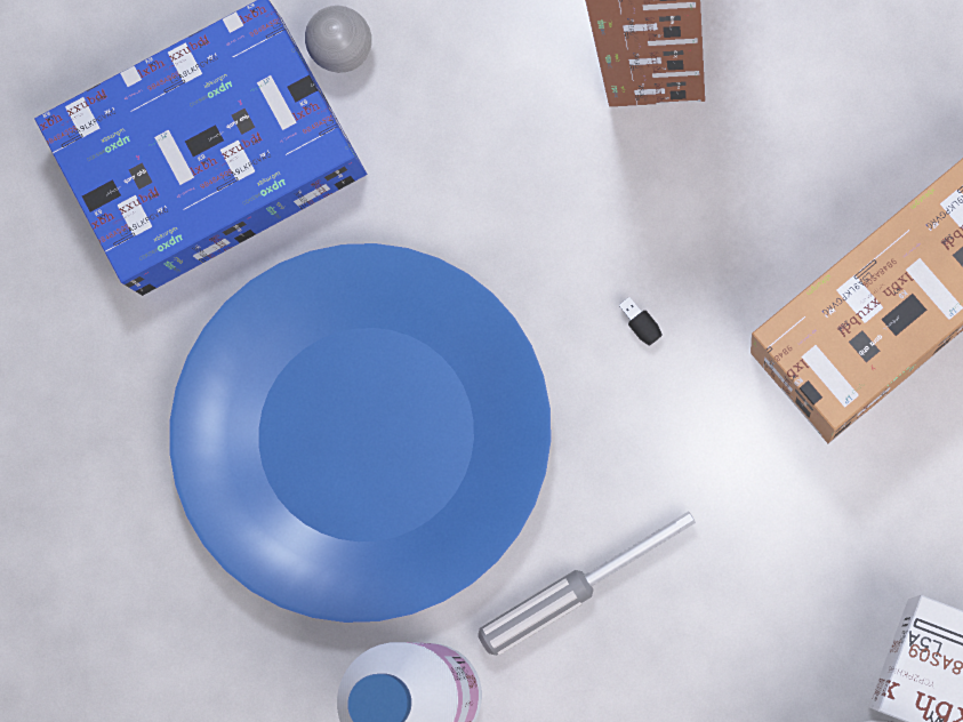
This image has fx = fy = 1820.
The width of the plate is 223 mm.
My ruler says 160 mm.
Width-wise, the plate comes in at 160 mm.
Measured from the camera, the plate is 779 mm away.
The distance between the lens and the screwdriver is 760 mm.
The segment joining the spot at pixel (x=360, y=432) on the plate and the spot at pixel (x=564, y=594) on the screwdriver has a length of 114 mm.
